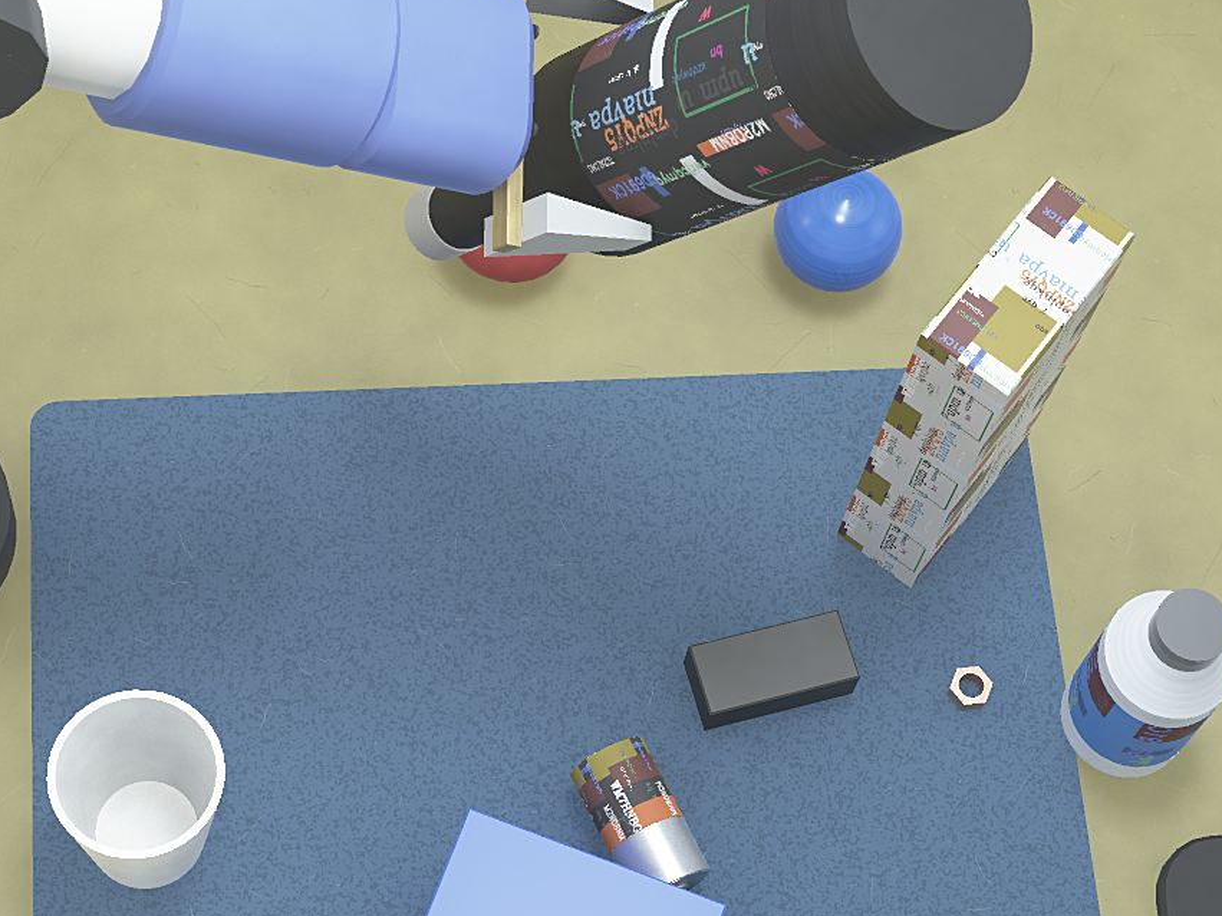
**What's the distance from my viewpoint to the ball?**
127.9 centimeters

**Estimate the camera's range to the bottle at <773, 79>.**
93.1 centimeters

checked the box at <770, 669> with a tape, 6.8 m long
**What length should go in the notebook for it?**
I think there's been a mix-up: it looks like 6.8 centimeters, not 6.8 m.

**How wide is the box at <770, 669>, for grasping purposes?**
3.4 centimeters

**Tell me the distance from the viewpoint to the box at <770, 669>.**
122.4 centimeters

